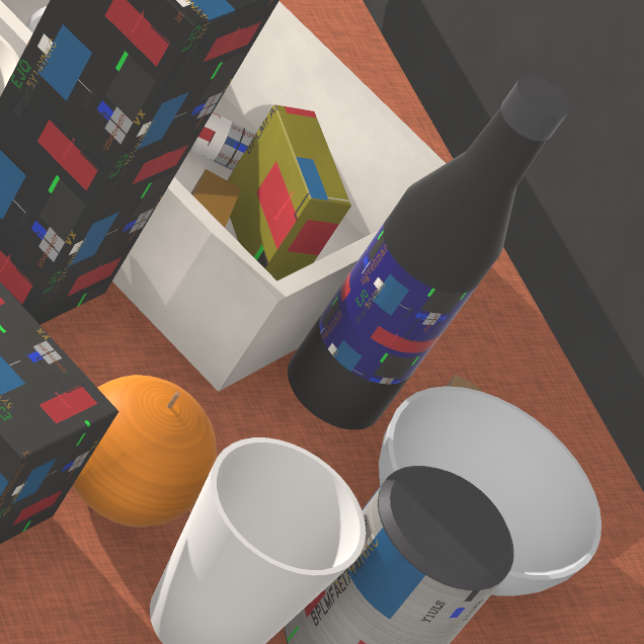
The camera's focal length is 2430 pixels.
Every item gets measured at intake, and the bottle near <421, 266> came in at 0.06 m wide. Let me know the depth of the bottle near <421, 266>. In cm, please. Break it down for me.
Actual size ≈ 6.0 cm (as stated)
Edges: (388, 218), (479, 281)
Size in the image = √((479 − 388)² + (281 − 218)²) = 111 px
Depth = focal length × actual size ÷ size in the image = 2430 × 6.0 ÷ 111 = 131.4 cm
